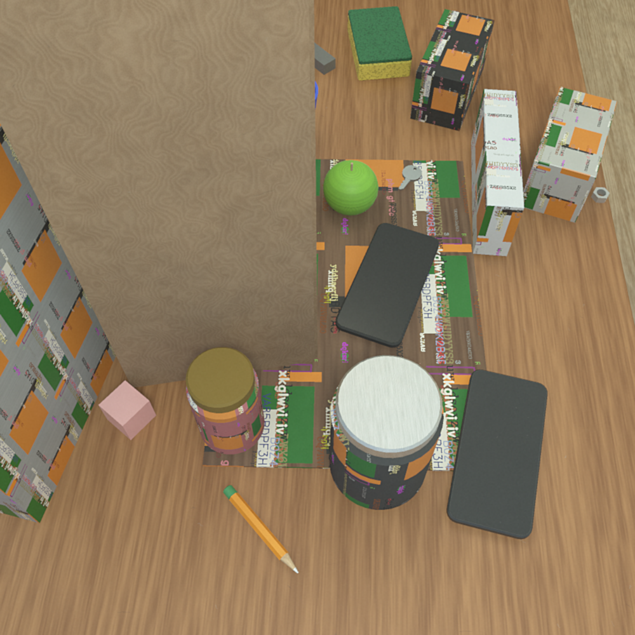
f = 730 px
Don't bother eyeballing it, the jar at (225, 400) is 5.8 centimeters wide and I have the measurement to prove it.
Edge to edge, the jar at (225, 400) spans 5.8 centimeters.
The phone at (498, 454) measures 7.5 centimeters across.
